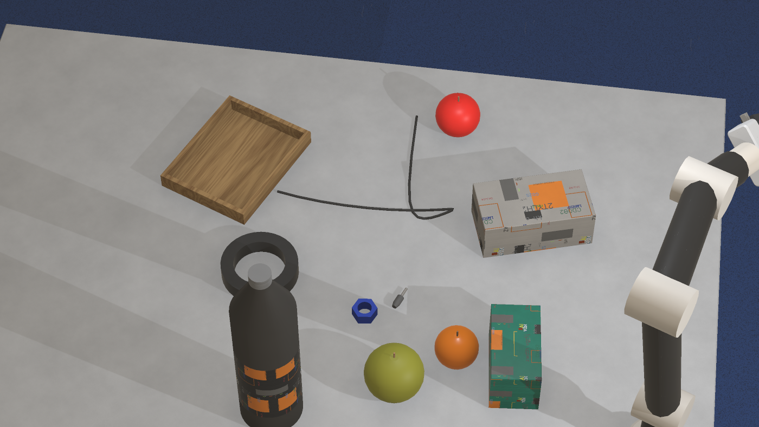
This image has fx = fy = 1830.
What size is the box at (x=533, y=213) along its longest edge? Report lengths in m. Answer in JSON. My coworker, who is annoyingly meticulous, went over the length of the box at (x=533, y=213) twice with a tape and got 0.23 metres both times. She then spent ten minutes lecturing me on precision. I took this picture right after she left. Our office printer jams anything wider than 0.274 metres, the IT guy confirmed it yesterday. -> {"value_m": 0.23}
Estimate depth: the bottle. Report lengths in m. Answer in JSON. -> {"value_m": 3.11}
